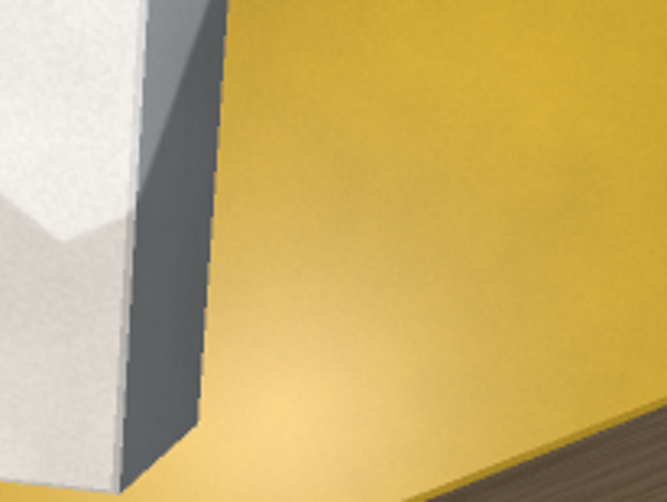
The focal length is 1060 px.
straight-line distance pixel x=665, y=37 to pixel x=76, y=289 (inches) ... 3.8
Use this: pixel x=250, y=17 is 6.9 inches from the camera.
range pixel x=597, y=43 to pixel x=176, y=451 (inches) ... 3.8
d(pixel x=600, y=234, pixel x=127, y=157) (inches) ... 3
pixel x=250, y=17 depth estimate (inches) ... 6.9
